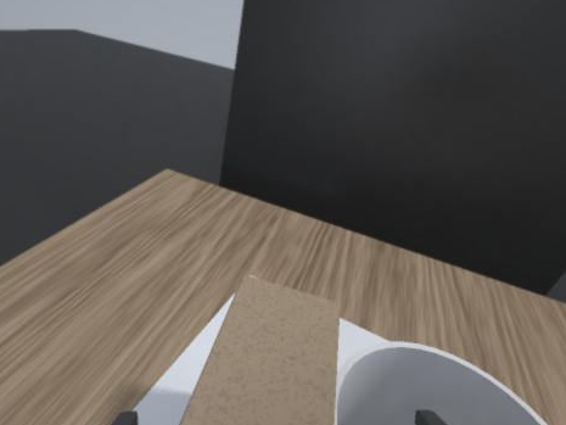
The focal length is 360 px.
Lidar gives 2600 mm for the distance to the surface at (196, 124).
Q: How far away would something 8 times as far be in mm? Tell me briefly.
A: Going by the figure you gave, it's 20800 mm.
